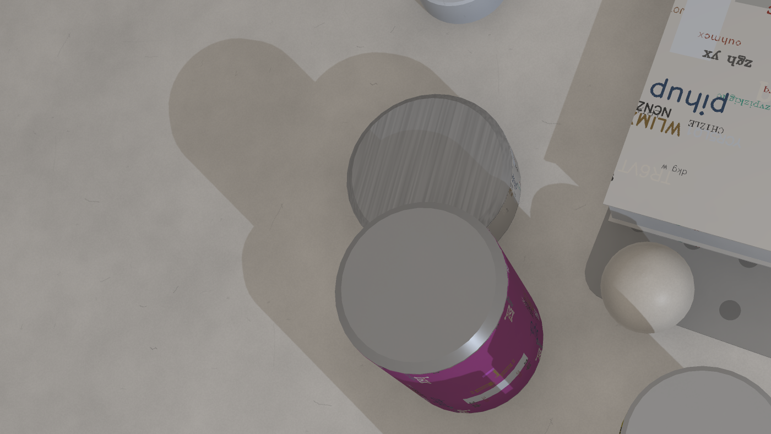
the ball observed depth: 527mm.
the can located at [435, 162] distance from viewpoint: 583mm.
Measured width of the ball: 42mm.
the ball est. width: 42mm.
